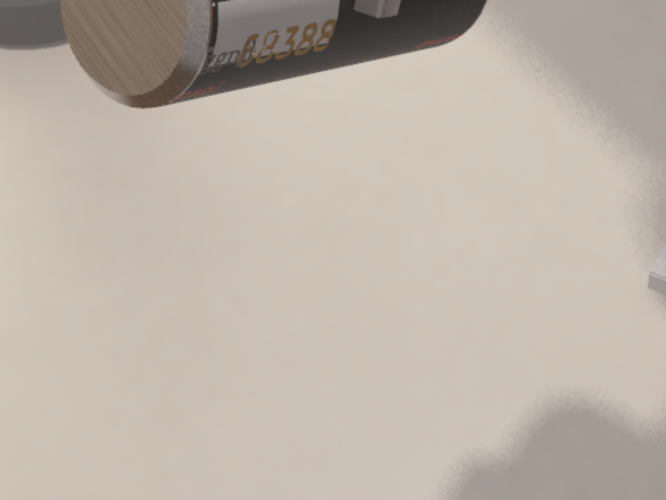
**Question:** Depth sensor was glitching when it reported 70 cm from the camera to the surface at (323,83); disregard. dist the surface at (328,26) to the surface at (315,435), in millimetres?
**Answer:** My estimate is 376 mm.

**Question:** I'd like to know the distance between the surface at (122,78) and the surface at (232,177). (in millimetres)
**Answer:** They're about 458 mm apart.

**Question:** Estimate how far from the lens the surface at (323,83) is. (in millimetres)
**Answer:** Around 1092 mm.

